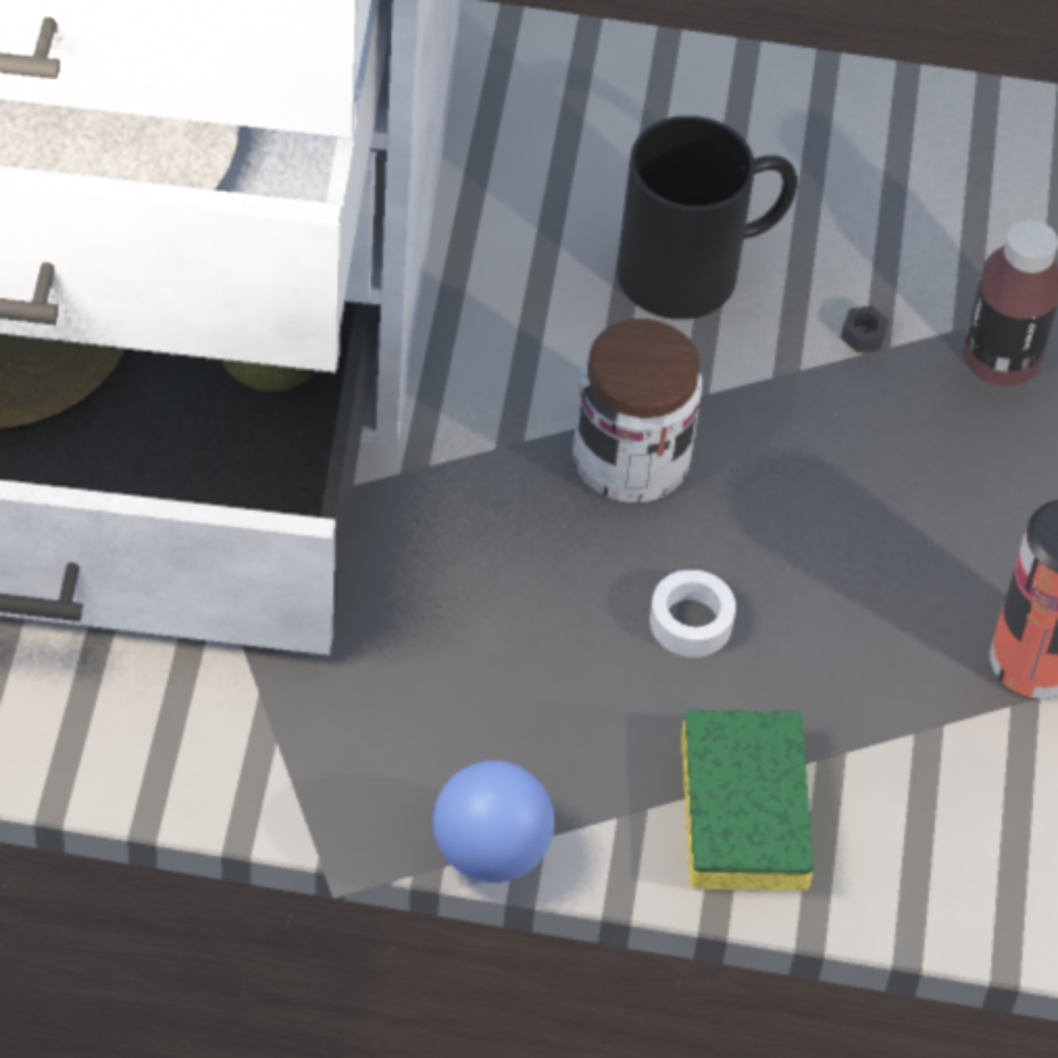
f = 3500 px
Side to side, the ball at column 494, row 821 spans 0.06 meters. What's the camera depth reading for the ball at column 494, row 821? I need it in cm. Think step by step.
Physical span = 6.0 cm, as given
Endpoints: (434, 821), (552, 821)
Span in the image = 552 − 434 = 118 px
Distance = focal length × physical span / span in the image = 3500 × 6.0 / 118 = 178.0 cm
